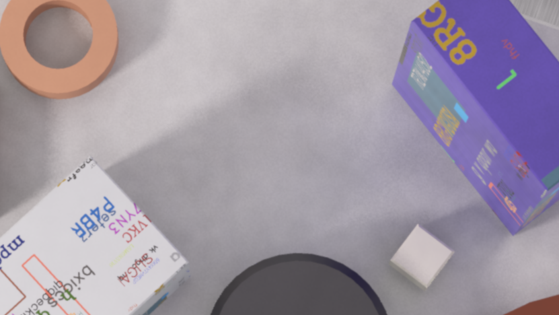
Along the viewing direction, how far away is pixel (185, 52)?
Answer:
1.56 metres
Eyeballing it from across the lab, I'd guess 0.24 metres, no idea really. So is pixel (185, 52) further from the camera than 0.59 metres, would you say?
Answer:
yes
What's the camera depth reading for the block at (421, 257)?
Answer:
1.53 metres
